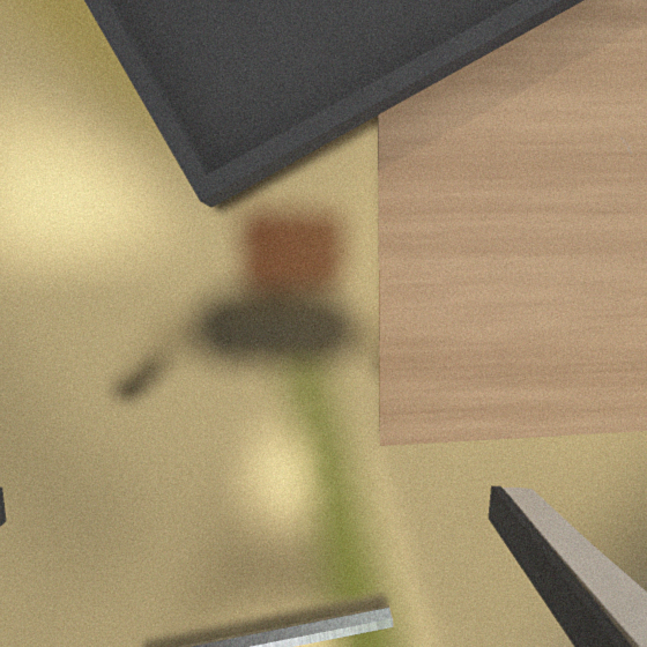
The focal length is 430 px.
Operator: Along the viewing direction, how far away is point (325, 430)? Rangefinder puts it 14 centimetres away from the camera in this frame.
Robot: 14 centimetres
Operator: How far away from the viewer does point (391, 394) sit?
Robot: 13.9 centimetres
